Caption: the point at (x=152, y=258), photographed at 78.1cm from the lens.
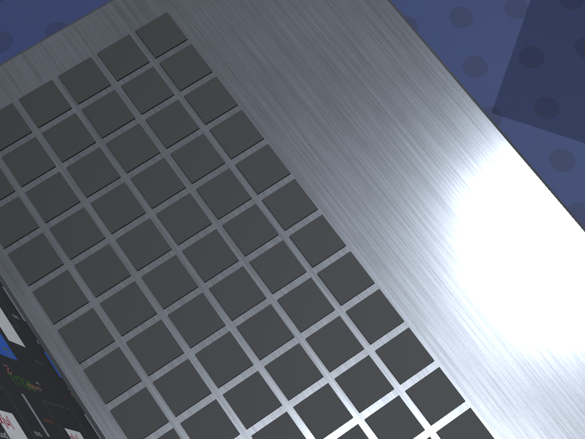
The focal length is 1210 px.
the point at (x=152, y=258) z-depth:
78.1cm
